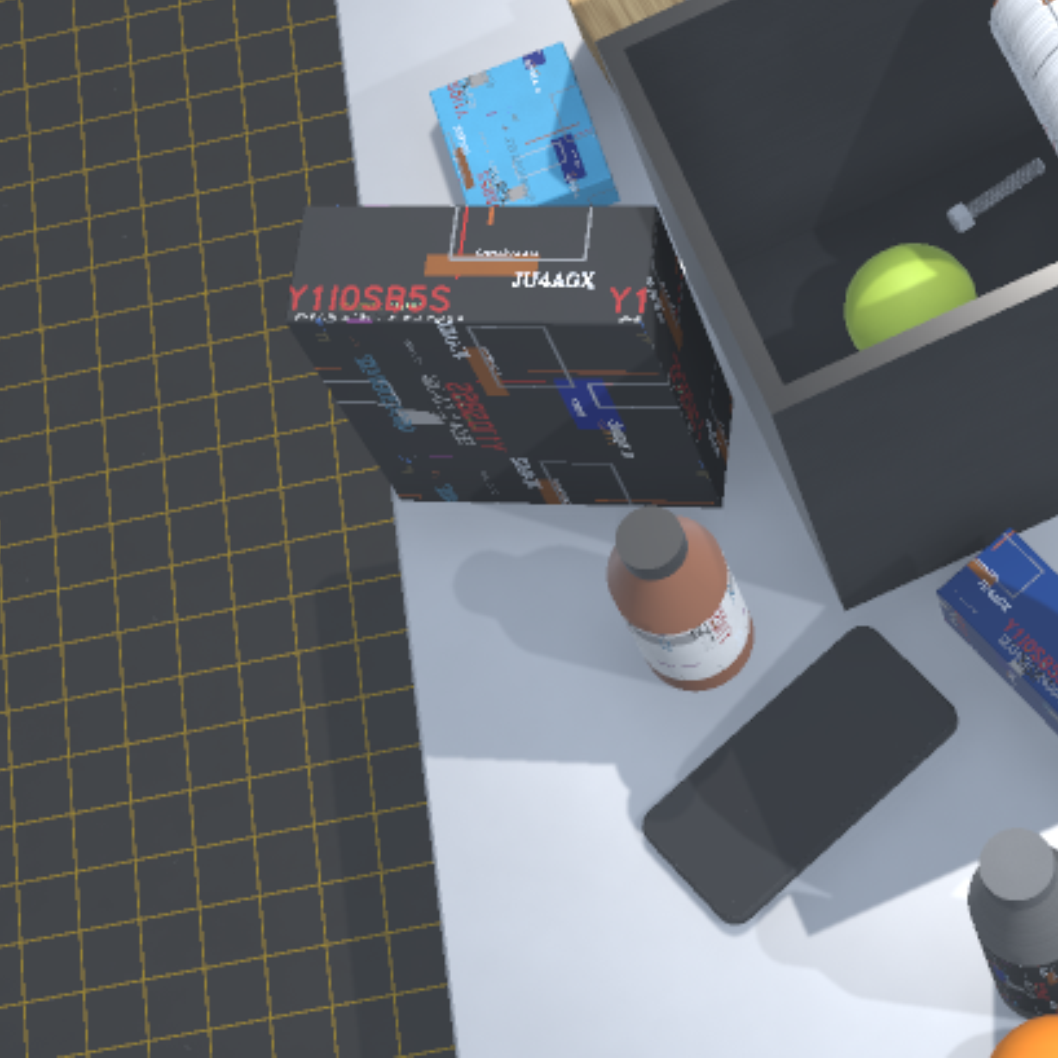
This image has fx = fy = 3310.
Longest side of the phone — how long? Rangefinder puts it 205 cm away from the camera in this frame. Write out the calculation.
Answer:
Depth = 205.0 cm, as given
Edges: (685, 878), (914, 669)
Size in the image = √((914 - 685)² + (878 - 669)²) = 310 px
Real size = depth · size in the image / focal length = 205.0 · 310 / 3310 = 19.2 cm
